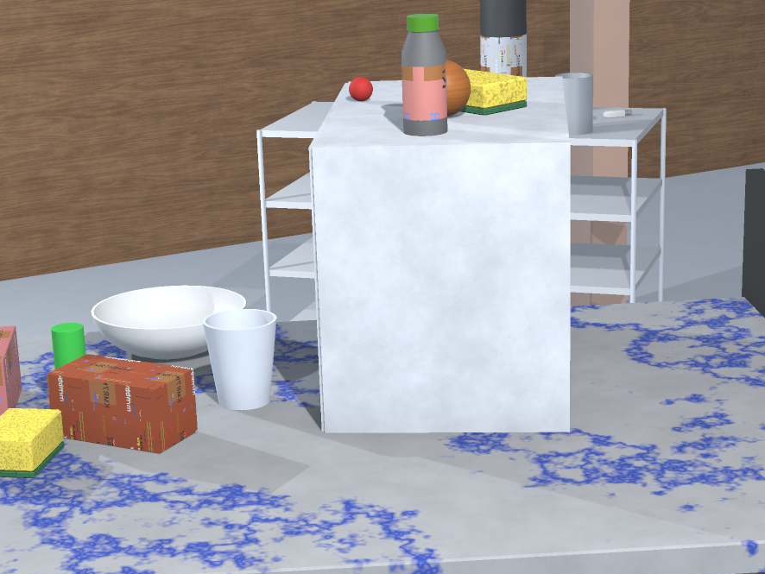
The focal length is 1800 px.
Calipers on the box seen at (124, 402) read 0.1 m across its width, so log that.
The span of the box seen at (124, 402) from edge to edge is 0.1 m.
